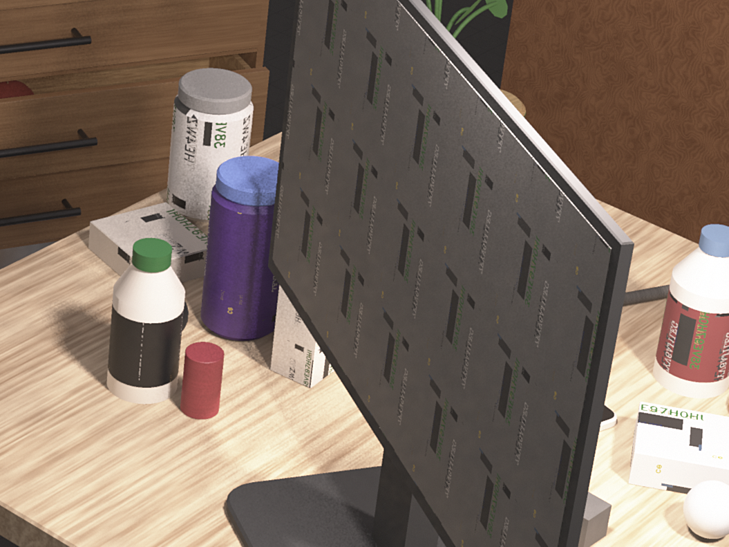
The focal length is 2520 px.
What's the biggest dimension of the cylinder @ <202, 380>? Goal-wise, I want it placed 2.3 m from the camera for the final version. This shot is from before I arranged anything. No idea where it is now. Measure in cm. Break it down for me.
Distance: about 193.5 cm
Edges: (198, 419), (205, 342)
Size in pixels = sqrt((205 - 198)^2 + (419 - 342)^2) = 77 px
True size = distance * size in pixels / focal length = 193.5 * 77 / 2520 = 5.9 cm
